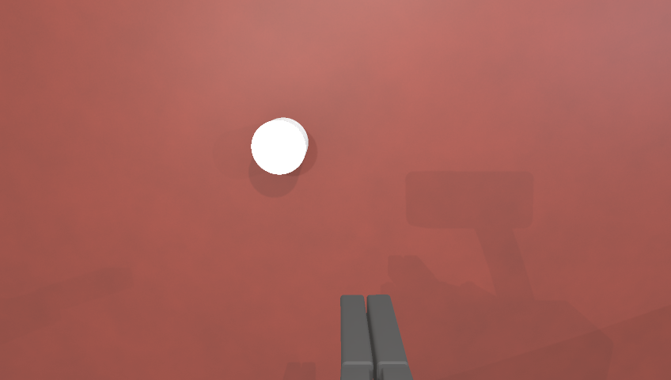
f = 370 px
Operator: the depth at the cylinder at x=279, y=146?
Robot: 22 cm
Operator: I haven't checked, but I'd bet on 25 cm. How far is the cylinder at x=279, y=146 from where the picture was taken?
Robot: 22 cm
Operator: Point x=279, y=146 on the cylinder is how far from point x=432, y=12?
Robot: 12.6 cm
